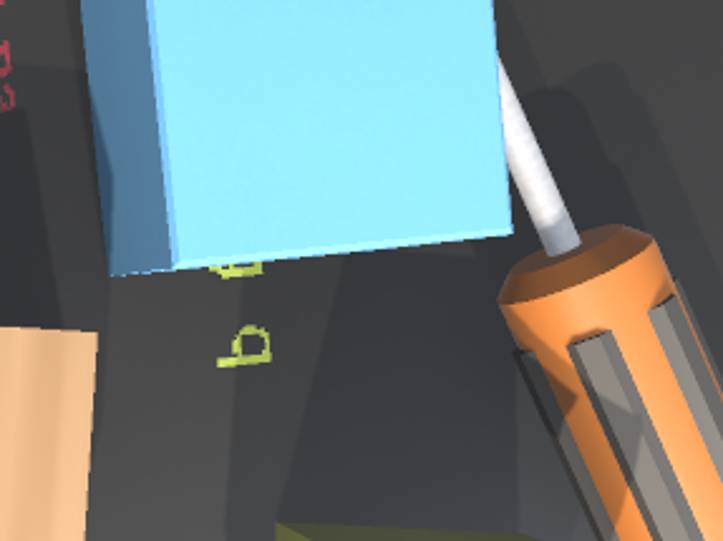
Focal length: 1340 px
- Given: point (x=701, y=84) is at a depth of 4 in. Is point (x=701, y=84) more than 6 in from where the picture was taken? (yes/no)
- No.
